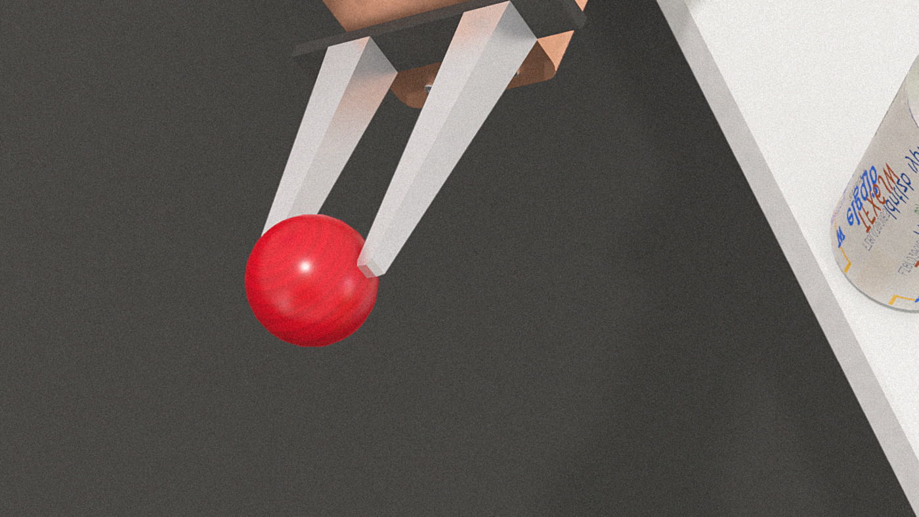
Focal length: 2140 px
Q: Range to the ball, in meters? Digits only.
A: 0.619
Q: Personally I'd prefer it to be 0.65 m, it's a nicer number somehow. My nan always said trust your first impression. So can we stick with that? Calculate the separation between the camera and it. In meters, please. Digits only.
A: 0.619
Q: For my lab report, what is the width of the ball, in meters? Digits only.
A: 0.034
